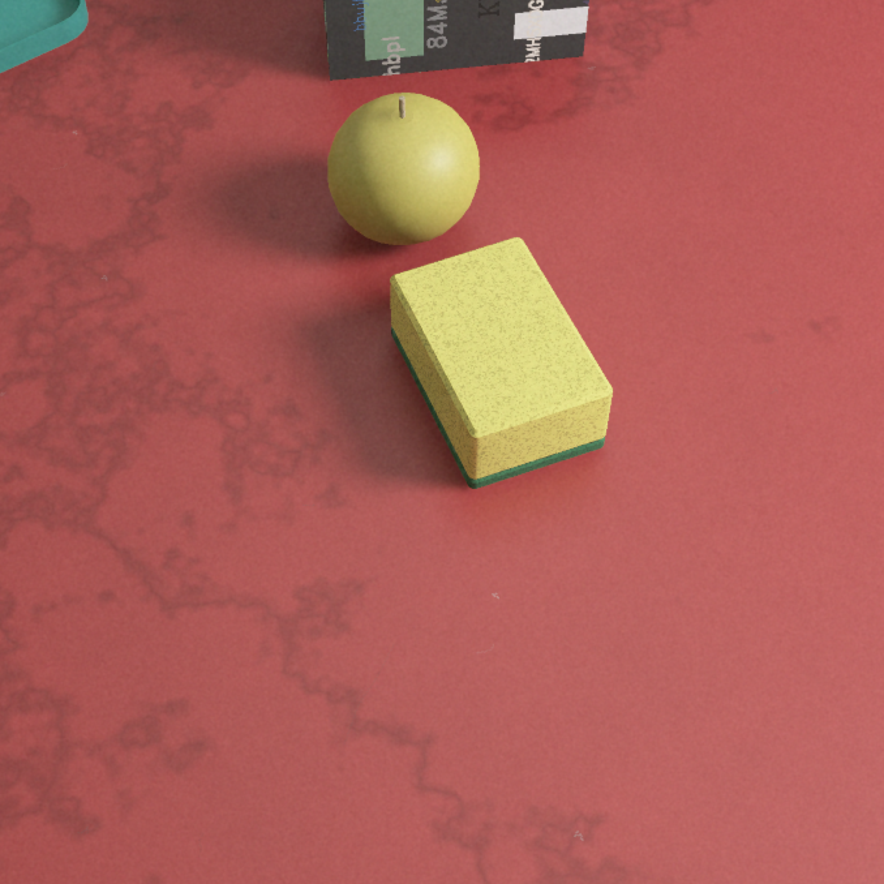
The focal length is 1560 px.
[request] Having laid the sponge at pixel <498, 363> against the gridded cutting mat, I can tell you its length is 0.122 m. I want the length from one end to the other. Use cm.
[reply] 12.2 cm
